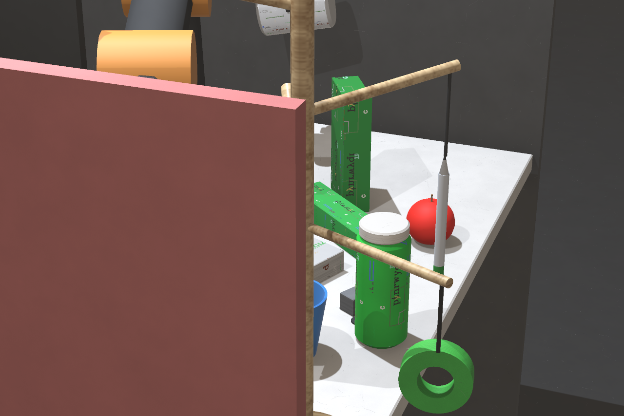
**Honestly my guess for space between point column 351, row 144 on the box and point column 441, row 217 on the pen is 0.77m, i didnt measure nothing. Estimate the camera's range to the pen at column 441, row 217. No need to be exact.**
approximately 1.15m

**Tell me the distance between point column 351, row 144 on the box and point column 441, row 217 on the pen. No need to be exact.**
approximately 0.51m

